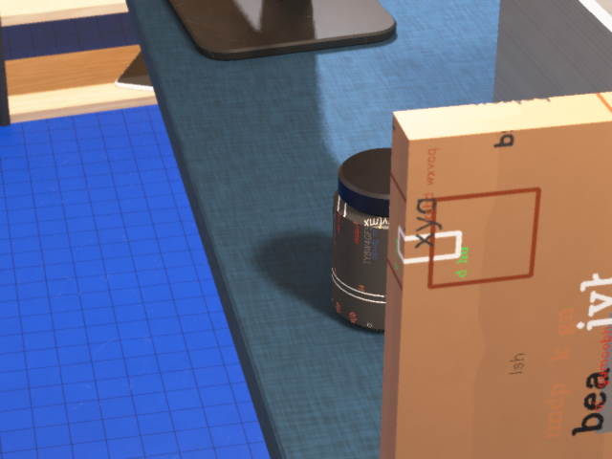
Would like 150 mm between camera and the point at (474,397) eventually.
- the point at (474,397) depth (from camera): 582 mm.
